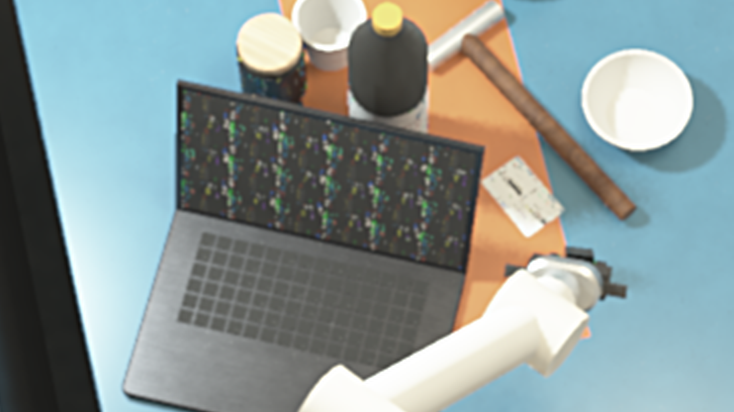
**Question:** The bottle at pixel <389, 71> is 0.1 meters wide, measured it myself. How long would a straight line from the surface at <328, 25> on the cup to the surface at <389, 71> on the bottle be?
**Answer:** Around 0.37 meters.

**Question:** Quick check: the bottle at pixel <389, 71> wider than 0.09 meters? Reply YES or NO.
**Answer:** YES.

